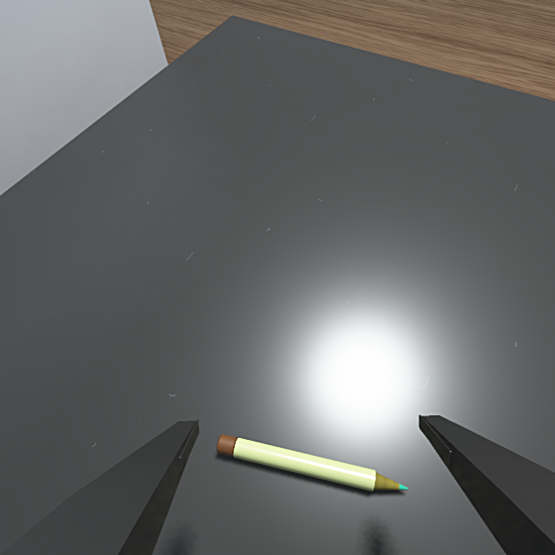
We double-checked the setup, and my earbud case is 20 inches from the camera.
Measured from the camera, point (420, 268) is 12 inches away.
